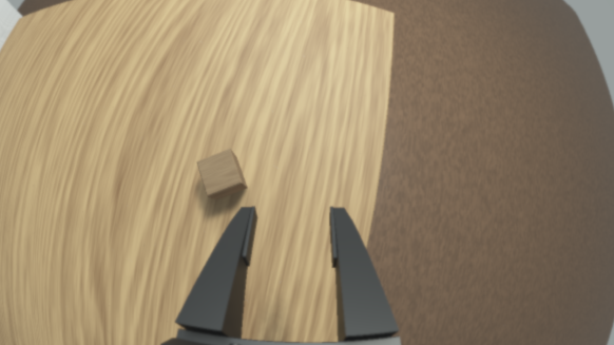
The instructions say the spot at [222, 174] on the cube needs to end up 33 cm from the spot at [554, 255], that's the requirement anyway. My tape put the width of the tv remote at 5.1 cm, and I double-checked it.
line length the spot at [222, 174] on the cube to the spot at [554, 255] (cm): 218
